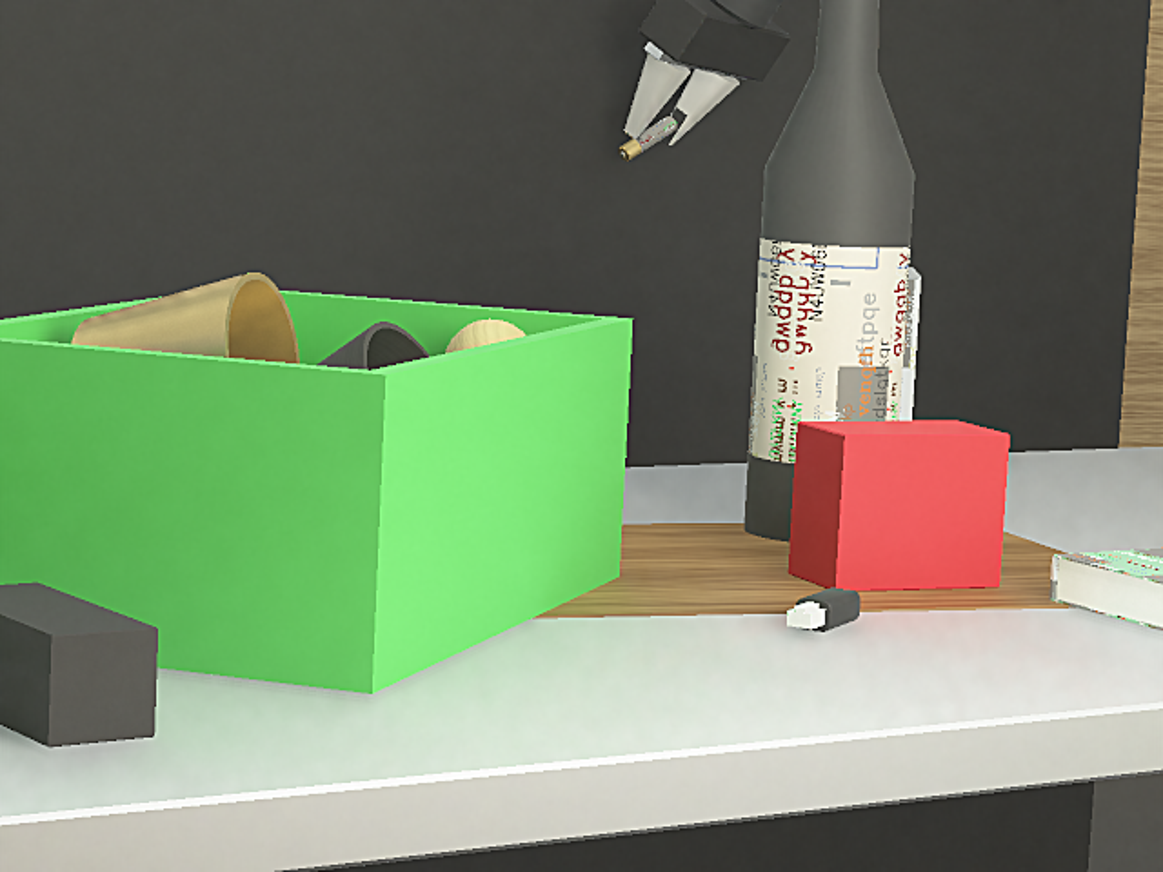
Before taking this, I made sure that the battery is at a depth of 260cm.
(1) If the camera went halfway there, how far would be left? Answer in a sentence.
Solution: That would be 130cm.
